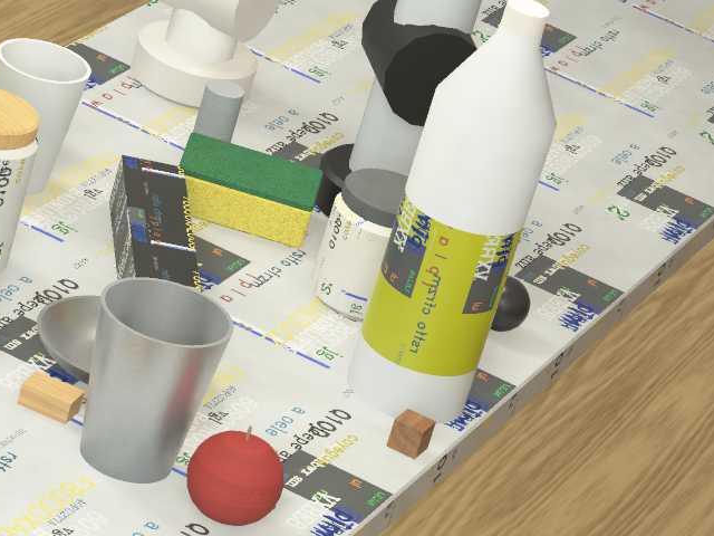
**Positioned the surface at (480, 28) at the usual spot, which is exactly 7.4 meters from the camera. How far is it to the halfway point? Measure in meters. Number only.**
3.7

